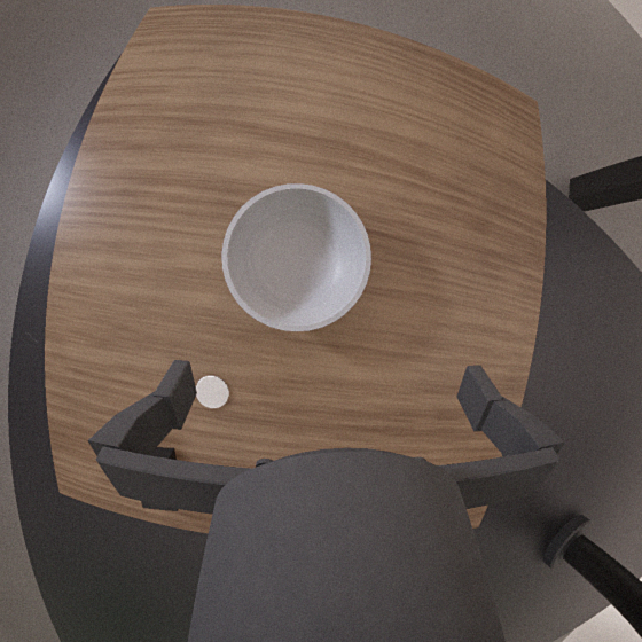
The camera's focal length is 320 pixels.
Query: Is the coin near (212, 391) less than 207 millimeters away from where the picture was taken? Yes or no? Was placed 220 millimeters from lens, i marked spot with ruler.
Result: no
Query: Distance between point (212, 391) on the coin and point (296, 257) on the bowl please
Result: From point (212, 391) on the coin to point (296, 257) on the bowl it is 115 millimeters.
